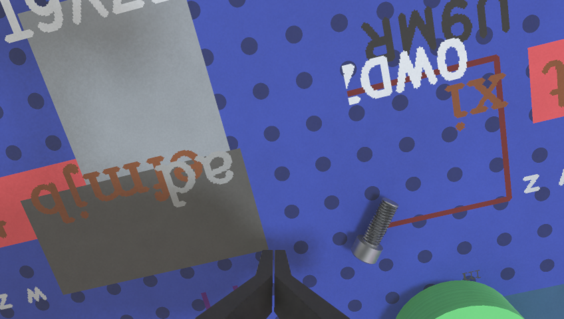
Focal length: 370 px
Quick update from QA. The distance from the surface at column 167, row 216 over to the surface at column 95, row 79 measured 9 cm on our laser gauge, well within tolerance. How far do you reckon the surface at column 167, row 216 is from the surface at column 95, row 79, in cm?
Using the given value, 9cm.
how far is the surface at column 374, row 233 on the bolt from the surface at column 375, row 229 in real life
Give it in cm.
I get 0.3cm.
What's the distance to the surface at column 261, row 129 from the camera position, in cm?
Depth: 21.5cm.
